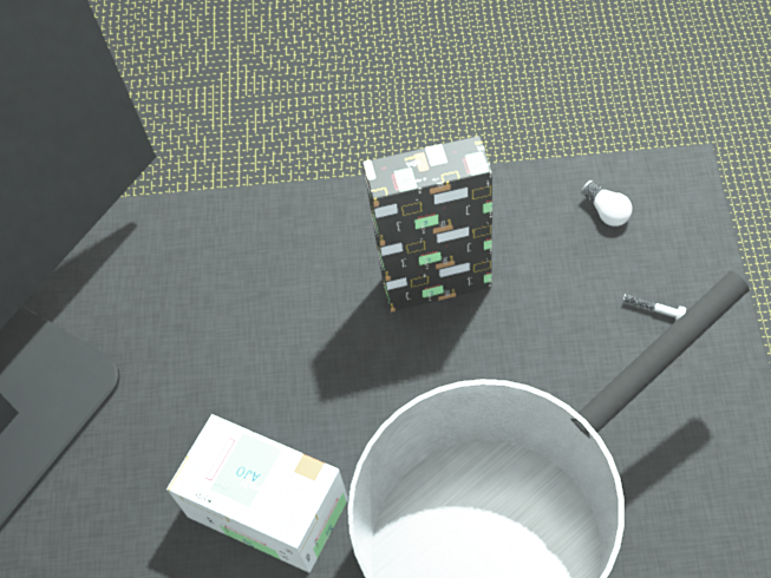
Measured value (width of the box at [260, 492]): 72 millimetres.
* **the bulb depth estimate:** 923 millimetres
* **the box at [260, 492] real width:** 72 millimetres
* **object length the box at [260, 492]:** 114 millimetres
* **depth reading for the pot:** 822 millimetres
